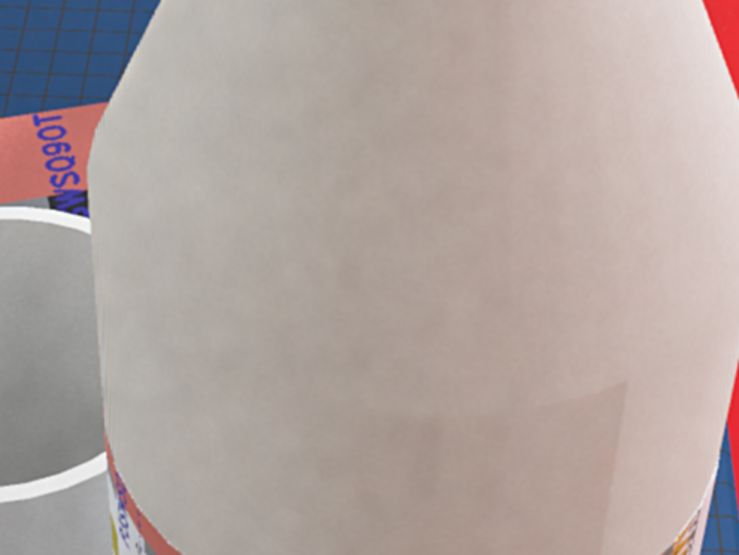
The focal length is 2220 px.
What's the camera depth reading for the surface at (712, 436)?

Estimated at 10 inches.

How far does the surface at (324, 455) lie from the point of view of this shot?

9 inches or so.

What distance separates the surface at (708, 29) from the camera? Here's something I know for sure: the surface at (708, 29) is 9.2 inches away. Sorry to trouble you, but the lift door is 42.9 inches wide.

9.2 inches, as you mentioned.

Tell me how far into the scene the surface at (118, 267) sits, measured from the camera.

9.2 inches.

